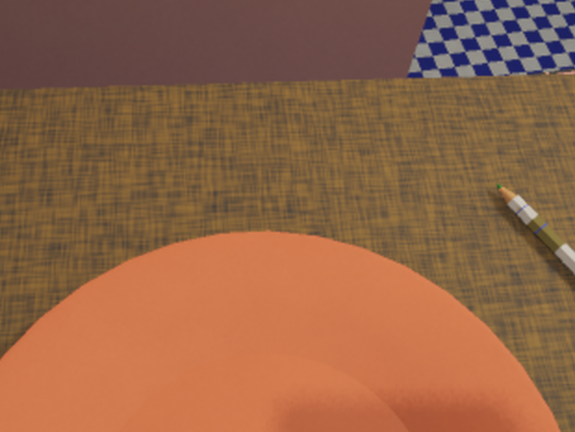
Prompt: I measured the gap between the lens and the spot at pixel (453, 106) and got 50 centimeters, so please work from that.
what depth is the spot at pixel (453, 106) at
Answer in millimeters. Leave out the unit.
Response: 500

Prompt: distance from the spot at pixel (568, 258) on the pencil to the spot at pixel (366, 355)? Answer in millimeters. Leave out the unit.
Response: 163

